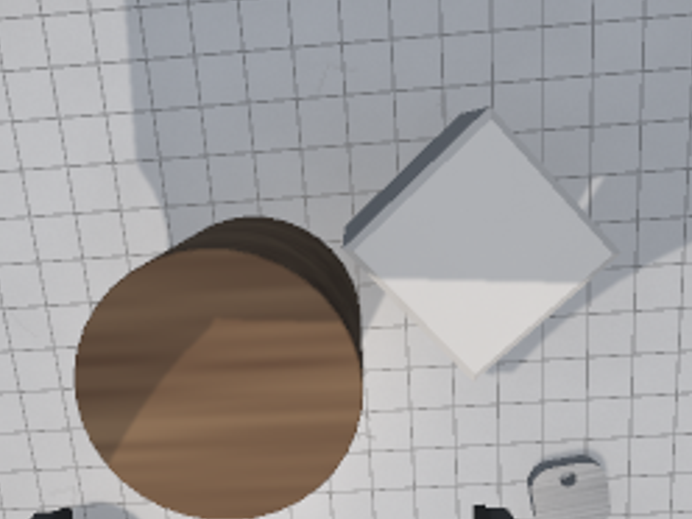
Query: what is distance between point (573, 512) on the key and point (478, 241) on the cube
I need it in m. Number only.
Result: 0.08
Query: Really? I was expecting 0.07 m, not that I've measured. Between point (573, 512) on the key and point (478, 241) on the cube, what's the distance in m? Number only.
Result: 0.08
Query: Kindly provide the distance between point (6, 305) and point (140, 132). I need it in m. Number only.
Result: 0.05
